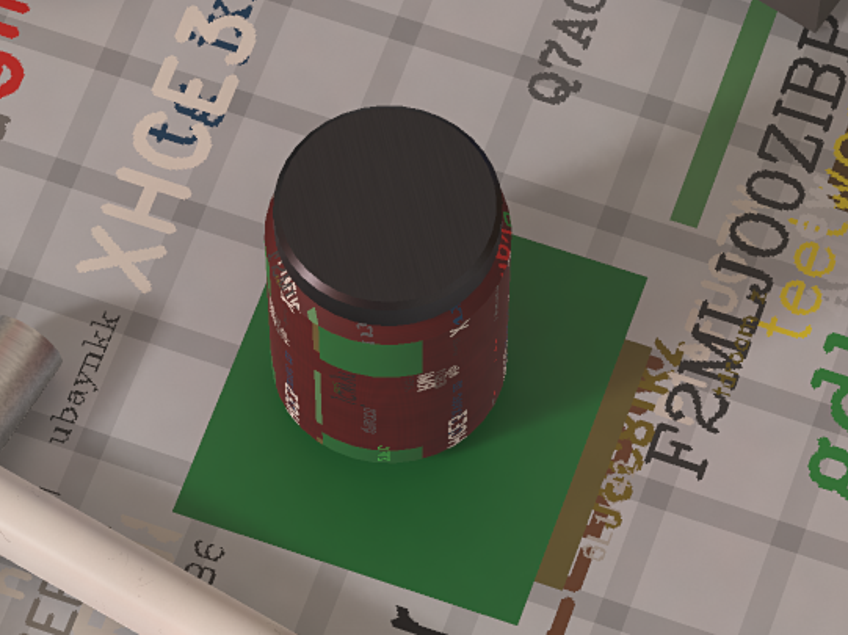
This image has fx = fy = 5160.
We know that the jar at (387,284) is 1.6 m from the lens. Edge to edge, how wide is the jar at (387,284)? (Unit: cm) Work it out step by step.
Distance = 160.0 cm (your figure)
Edge pixels: (267, 283), (508, 283)
Span in the image = 508 - 267 = 241 px
Actual span = distance · span in the image / focal length = 160.0 · 241 / 5160 = 7.5 cm
